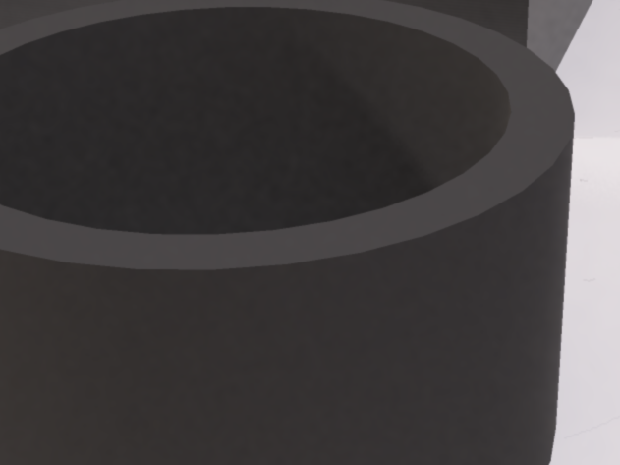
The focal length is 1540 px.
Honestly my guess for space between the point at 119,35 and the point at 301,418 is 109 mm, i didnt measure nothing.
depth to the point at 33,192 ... 233 mm
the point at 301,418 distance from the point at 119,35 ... 85 mm
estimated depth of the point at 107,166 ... 242 mm
